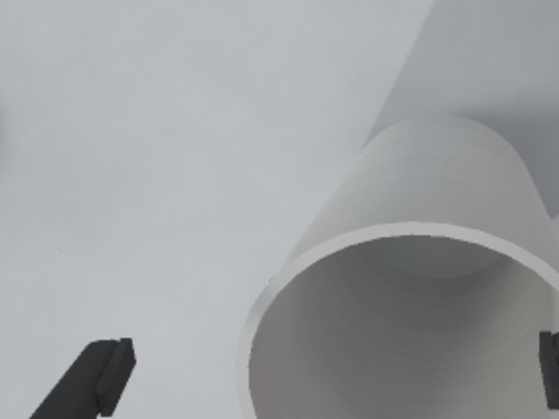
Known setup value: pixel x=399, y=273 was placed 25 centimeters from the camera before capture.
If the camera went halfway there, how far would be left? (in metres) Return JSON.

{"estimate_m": 0.125}

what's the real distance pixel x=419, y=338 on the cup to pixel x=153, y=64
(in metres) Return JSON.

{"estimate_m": 0.099}

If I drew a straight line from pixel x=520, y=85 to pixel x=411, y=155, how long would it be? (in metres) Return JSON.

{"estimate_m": 0.045}

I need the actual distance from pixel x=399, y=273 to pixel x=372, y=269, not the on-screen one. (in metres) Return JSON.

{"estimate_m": 0.01}

